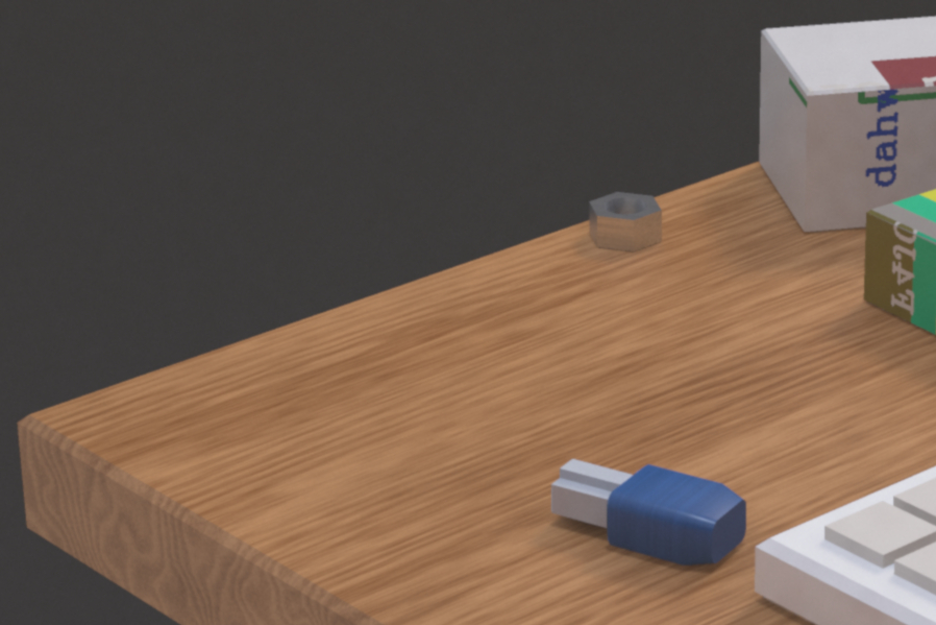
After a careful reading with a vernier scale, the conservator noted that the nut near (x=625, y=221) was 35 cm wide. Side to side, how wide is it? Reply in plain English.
I think there's been a mix-up: it looks like 2 cm, not 35 cm.

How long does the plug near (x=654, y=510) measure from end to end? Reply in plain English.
Estimated 4 cm.

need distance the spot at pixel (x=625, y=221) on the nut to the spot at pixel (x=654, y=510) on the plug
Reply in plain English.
Roughly 16 cm.

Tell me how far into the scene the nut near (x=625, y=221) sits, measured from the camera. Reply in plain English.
Approximately 83 cm.

